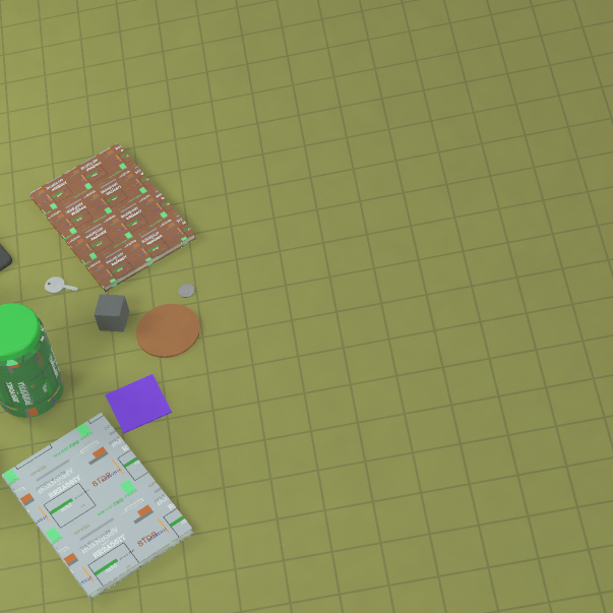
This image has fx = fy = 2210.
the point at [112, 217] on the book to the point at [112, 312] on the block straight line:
0.19 m
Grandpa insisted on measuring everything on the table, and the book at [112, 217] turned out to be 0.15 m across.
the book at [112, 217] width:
0.15 m
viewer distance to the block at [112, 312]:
2.94 m
